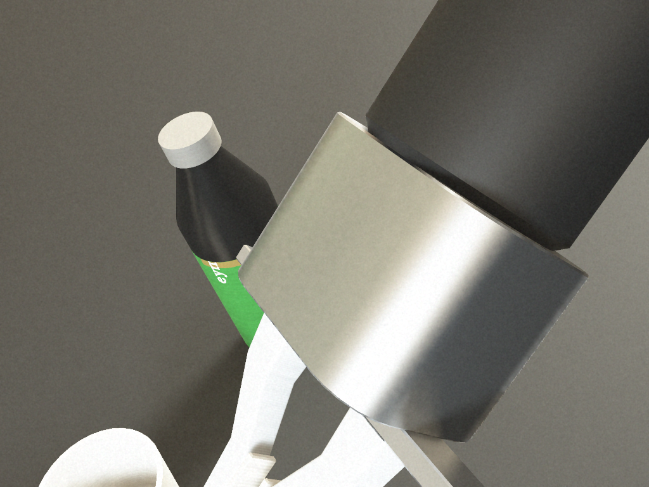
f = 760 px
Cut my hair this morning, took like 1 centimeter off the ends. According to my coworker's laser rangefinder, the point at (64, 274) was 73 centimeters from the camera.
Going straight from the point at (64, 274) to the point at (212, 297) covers 17 centimeters.
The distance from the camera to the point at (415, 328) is 20 centimeters.
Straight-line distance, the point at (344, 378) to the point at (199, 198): 29 centimeters.
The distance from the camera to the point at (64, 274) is 73 centimeters.
